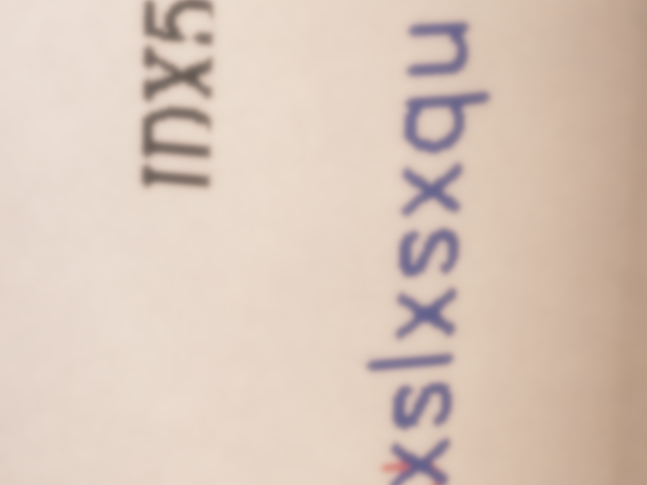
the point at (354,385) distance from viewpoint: 248 mm
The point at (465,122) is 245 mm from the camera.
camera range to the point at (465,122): 245 mm
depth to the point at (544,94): 248 mm
